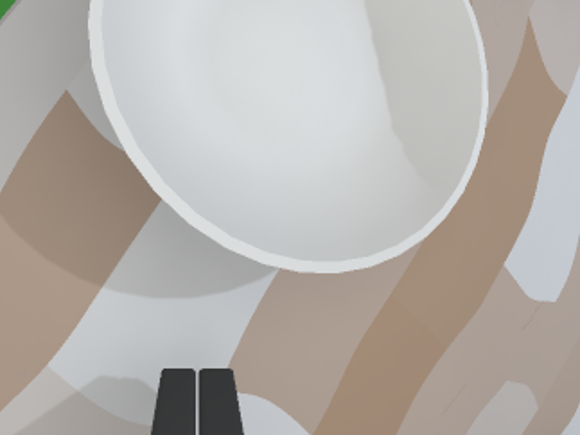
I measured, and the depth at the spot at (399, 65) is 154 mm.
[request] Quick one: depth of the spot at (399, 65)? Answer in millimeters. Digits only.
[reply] 154
